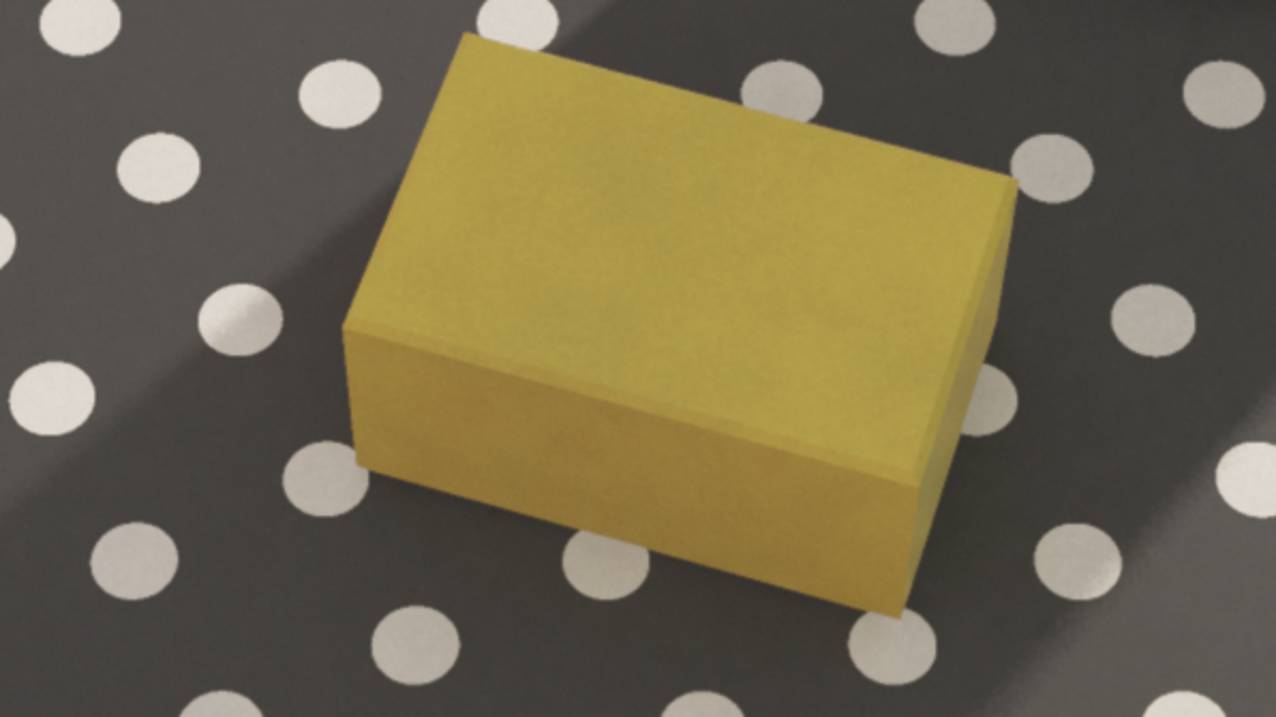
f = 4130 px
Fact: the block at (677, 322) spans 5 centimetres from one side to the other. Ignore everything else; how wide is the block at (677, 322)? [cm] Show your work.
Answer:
Actual size = 5.0 cm (your figure)
No estimate is needed, so the answer is 5.0 cm.
